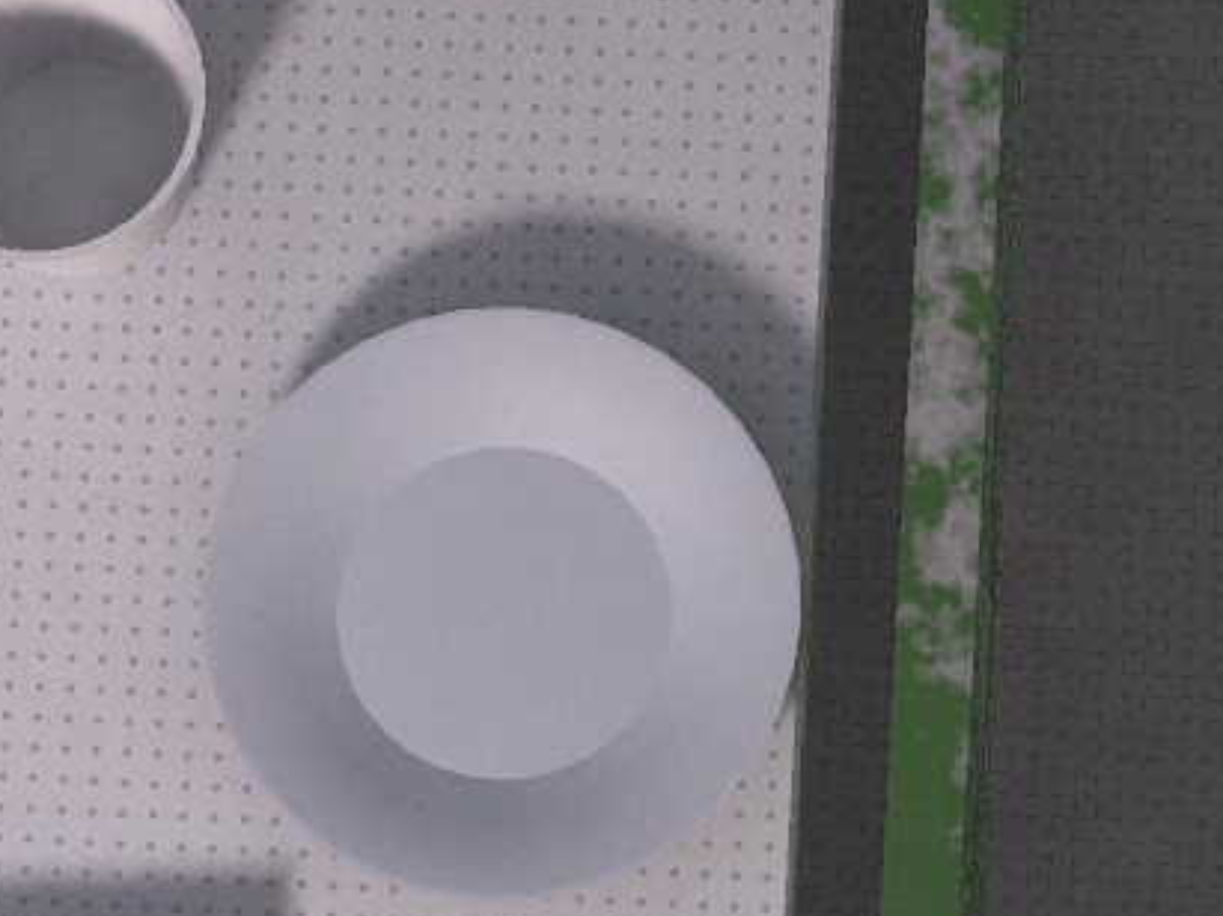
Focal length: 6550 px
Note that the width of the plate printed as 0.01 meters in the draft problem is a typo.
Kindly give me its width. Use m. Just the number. 0.16
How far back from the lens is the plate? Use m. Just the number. 1.81
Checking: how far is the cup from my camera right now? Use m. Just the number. 1.84
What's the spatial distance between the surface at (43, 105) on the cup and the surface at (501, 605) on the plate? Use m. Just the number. 0.19
